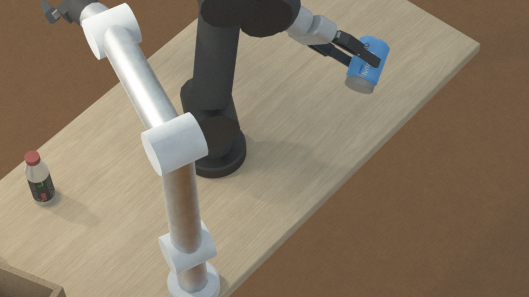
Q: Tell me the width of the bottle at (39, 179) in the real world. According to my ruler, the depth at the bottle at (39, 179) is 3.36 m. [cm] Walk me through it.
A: Depth ≈ 336.0 cm, as given
Edges: (28, 181), (50, 174)
Apparent span = √((50 - 28)² + (181 - 174)²) = 23 px
Focal length ≈ 1220 px
True span = depth × apparent span / focal length = 336.0 × 23 / 1220 = 6.3 cm
